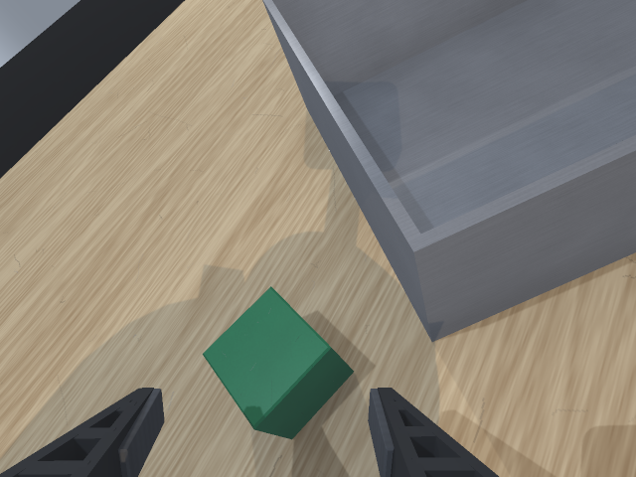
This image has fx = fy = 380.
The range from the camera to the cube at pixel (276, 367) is 15.1 centimeters.
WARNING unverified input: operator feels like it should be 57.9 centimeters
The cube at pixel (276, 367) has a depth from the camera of 15.1 centimeters.
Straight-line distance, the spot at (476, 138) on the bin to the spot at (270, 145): 14.7 centimeters.
